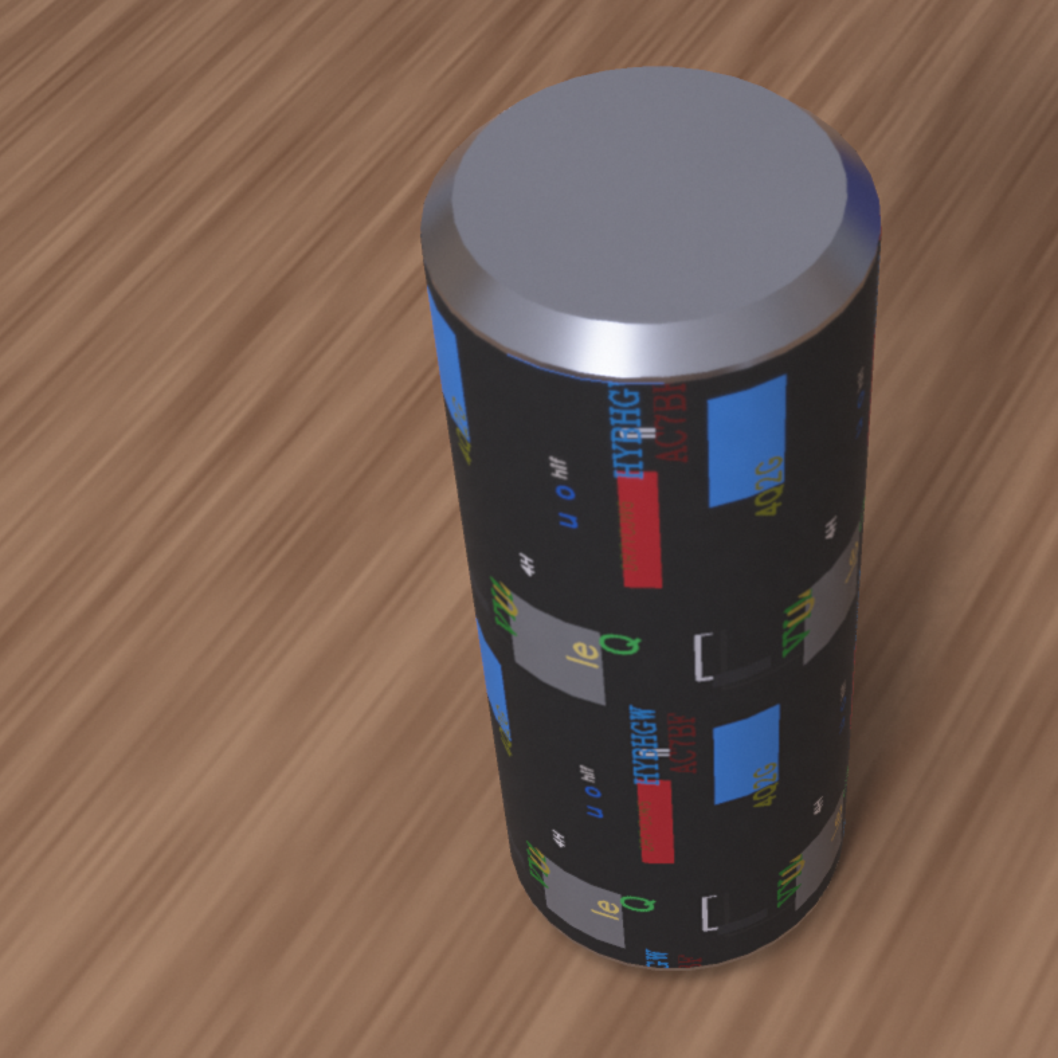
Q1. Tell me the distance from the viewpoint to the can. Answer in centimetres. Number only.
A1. 25

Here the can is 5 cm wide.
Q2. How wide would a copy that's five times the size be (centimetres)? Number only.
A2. 25

